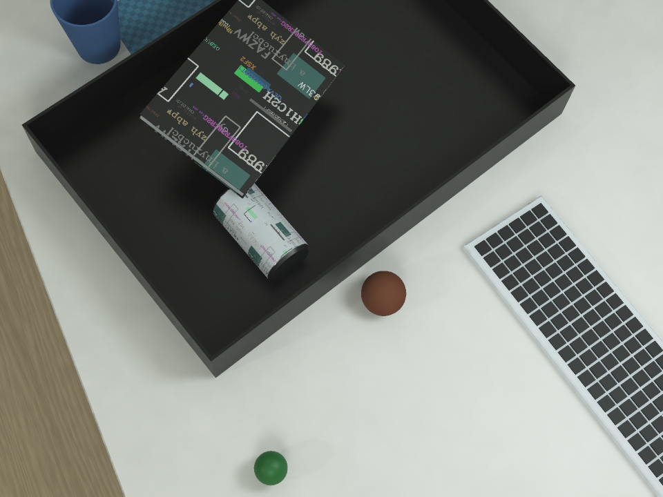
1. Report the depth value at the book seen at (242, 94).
Depth: 1.28 m.
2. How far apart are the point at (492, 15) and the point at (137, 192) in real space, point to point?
0.54 m
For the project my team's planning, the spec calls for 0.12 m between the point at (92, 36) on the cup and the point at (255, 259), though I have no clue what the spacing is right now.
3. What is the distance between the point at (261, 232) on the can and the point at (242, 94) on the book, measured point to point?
approx 0.18 m
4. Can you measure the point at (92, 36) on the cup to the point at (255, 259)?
Straight line: 0.37 m.
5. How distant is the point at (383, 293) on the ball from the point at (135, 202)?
Around 0.35 m, point to point.
